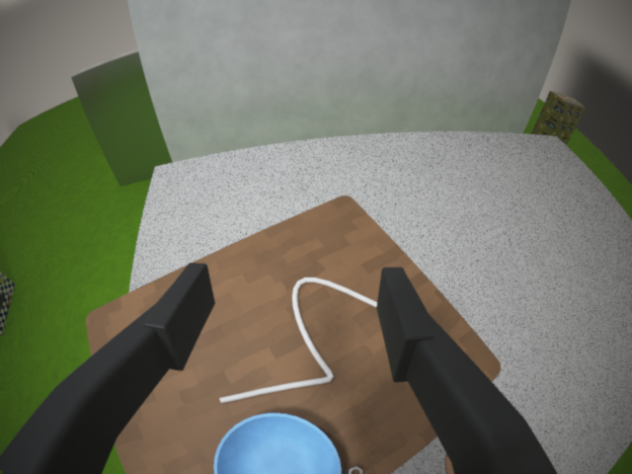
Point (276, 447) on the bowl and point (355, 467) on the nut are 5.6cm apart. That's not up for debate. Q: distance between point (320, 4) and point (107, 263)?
112.5cm
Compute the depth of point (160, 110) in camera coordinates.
38.1cm
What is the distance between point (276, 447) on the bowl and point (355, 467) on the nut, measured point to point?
5.6cm
